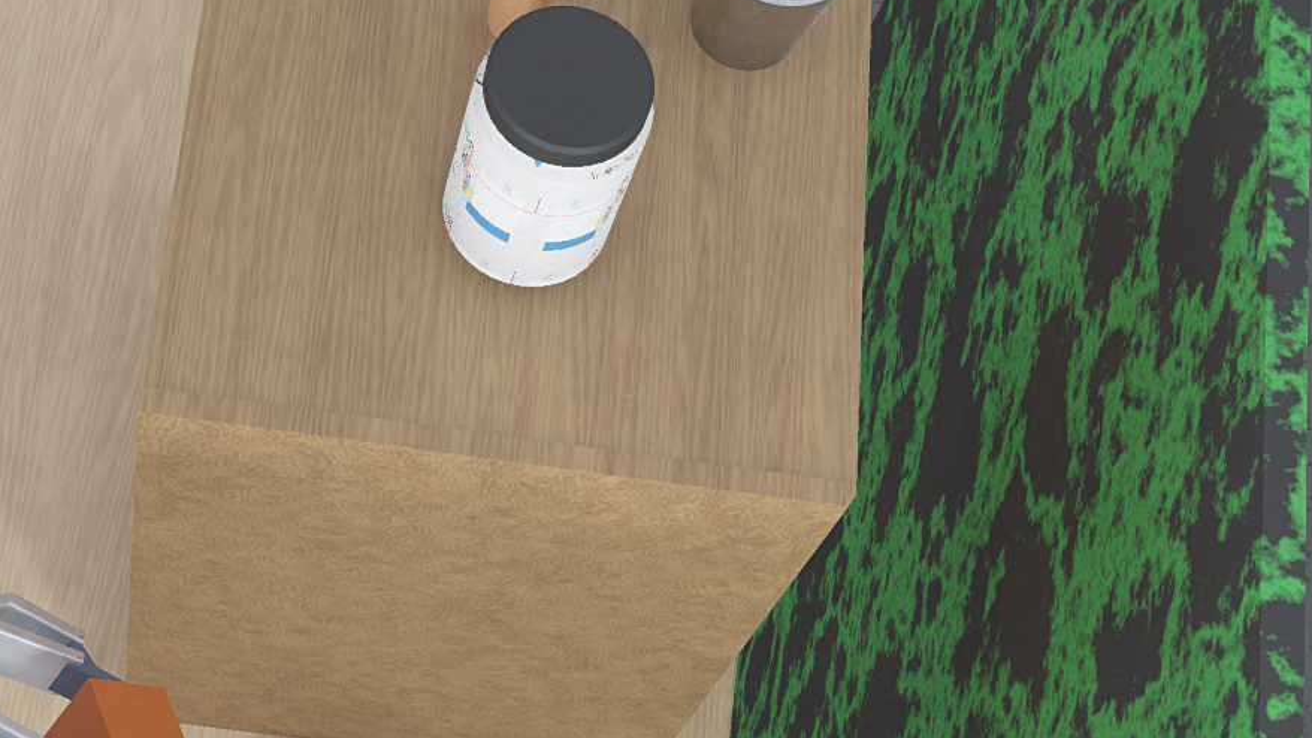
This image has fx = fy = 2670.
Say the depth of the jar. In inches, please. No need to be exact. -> 42
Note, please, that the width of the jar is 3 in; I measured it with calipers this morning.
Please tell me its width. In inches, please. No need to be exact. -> 3
